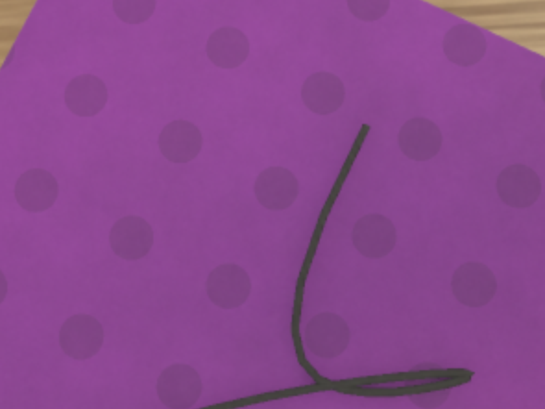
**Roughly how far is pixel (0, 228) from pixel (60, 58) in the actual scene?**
Approximately 3 inches.

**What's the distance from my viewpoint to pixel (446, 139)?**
The camera is 15.5 inches from pixel (446, 139).

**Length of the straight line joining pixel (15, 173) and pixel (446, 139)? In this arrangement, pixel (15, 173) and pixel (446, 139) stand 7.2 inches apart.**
I get 7.2 inches.

